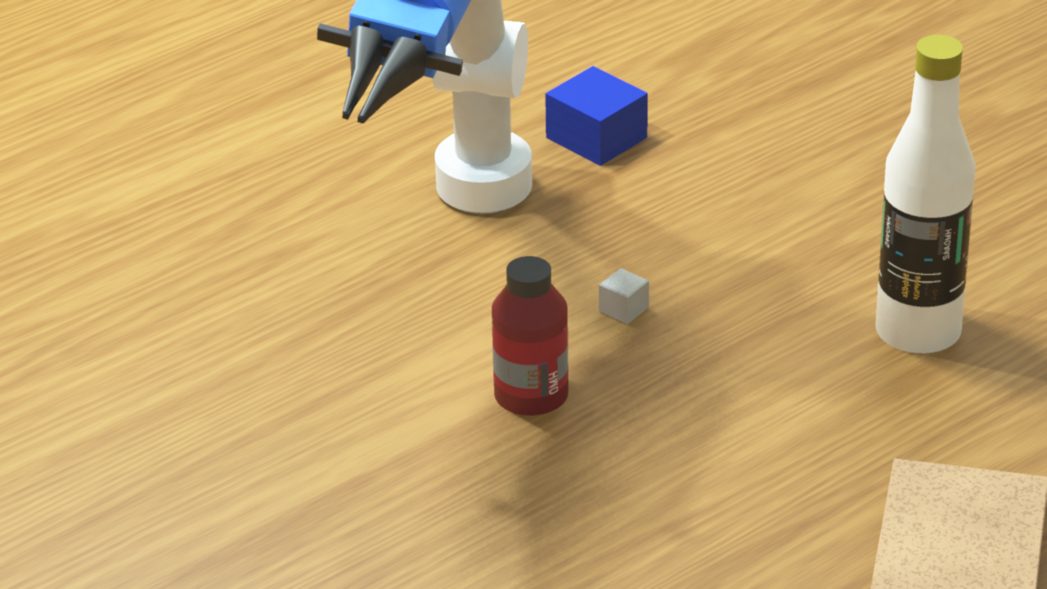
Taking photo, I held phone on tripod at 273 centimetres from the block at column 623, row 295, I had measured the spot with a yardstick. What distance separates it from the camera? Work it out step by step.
Depth ≈ 273.0 cm, as given
There's nothing to calculate: the depth is 273.0 cm.
